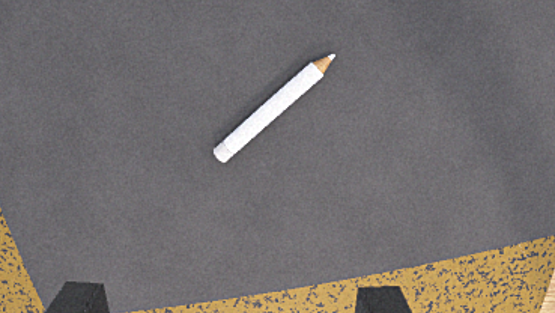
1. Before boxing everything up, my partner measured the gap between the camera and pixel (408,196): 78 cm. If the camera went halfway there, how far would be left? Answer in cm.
39
